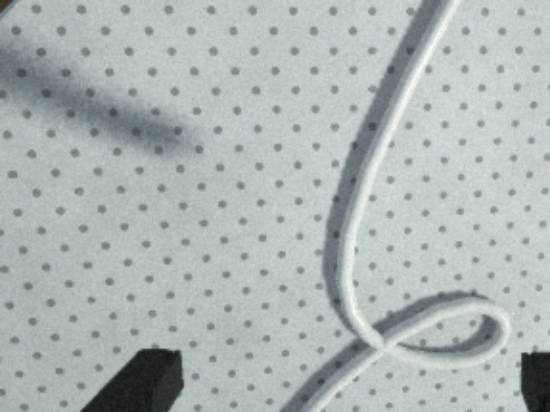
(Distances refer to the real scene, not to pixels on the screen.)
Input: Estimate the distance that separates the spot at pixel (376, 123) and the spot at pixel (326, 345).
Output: 8.5cm
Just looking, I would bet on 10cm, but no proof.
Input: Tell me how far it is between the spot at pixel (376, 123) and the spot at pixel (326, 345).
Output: 8.5cm
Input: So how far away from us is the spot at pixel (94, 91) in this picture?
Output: 18.2cm
